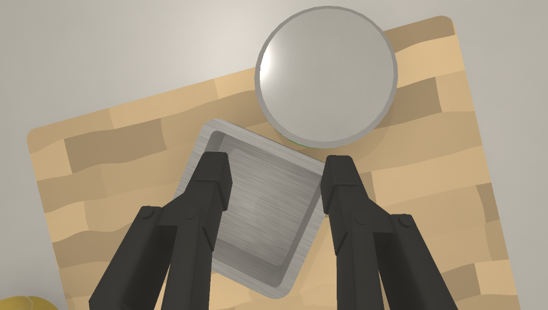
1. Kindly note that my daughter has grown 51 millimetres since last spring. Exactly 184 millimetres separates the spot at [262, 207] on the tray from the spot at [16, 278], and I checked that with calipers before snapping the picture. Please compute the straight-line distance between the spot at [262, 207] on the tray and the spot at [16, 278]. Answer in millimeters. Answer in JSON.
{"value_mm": 184}
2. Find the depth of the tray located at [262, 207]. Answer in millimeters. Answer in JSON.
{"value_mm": 144}
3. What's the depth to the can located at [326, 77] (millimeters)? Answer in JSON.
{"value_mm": 113}
